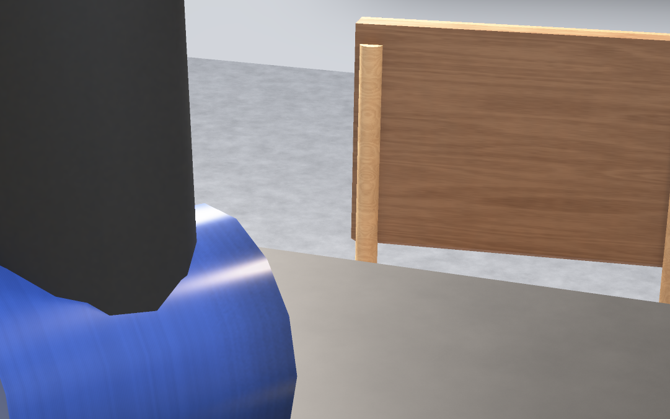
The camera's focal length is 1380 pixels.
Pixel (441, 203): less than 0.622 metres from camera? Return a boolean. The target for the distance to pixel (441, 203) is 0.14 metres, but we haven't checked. False.
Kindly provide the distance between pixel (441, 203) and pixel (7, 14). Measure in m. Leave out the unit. 1.272
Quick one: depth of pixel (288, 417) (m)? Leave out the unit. 0.536
